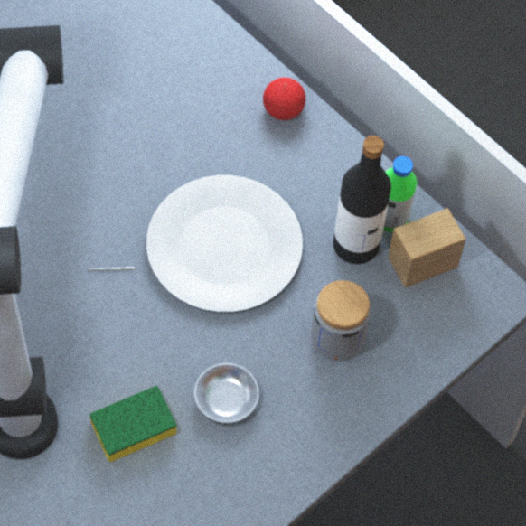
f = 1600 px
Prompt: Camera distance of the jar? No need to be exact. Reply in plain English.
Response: The scene depth at the jar is 240 centimeters.

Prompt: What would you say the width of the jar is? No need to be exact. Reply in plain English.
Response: For the jar, the width is 8 centimeters.

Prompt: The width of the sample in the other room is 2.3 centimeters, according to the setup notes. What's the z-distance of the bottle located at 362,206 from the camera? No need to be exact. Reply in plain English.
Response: In camera coordinates, the bottle located at 362,206 has a depth of 242 centimeters.

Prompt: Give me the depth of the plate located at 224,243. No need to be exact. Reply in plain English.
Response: The depth of the plate located at 224,243 is 260 centimeters.

